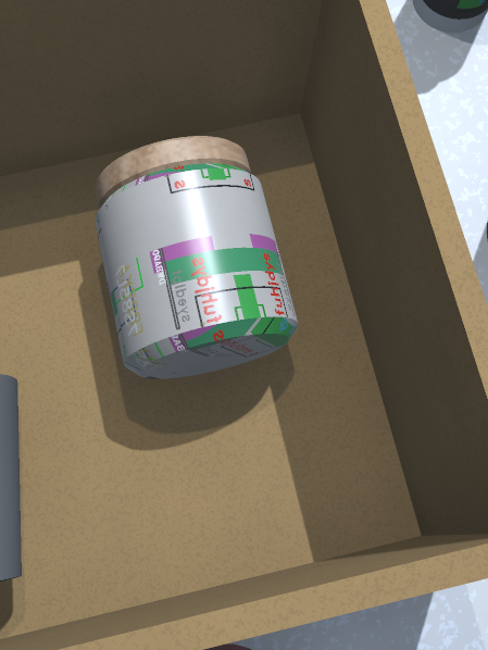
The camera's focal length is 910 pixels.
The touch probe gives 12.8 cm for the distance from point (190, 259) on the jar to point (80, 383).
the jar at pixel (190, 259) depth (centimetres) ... 46.3
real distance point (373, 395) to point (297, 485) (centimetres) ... 7
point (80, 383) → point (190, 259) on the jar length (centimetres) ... 12.8
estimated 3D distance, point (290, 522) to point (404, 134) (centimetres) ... 24.7
